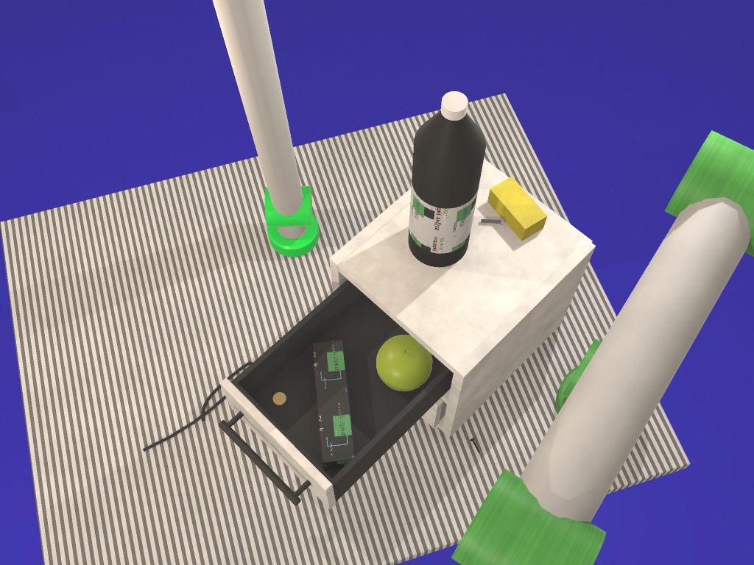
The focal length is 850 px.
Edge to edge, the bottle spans 84 millimetres.
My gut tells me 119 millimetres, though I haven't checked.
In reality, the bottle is 84 millimetres wide.
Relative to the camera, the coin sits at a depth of 1254 millimetres.
